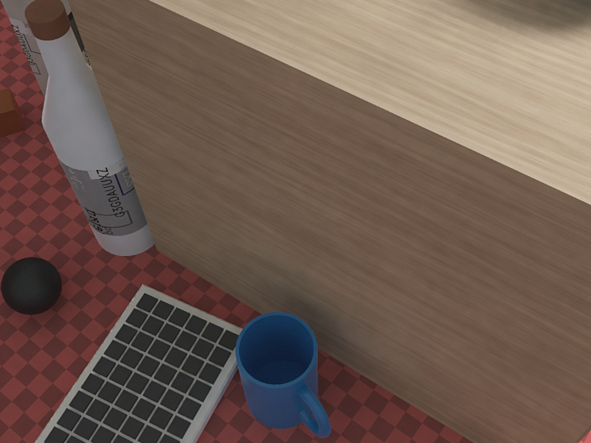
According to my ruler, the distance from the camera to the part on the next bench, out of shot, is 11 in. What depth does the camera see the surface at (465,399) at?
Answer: 24.1 in
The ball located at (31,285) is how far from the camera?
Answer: 28.1 in
